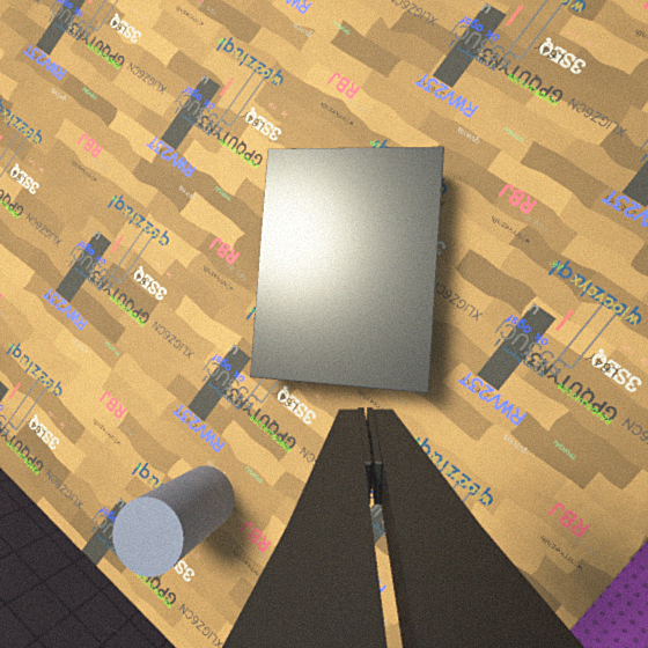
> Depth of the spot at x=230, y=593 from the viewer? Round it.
approx. 37 cm
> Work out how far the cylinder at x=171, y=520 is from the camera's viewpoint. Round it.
approx. 30 cm
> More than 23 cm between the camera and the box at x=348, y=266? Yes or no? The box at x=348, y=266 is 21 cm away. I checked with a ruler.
no
